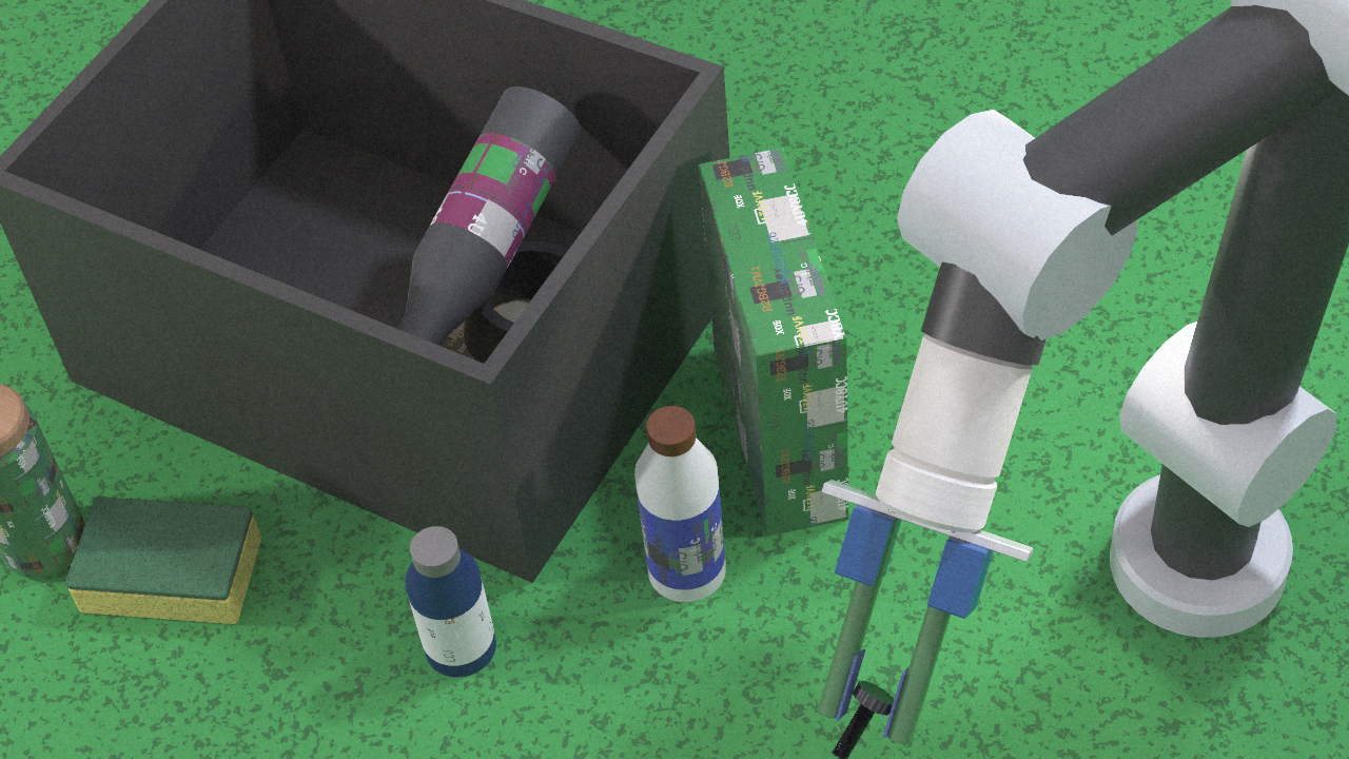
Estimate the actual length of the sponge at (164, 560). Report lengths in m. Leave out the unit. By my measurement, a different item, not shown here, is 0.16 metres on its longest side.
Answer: 0.12
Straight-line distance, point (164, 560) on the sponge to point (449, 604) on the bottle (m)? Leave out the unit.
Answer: 0.22
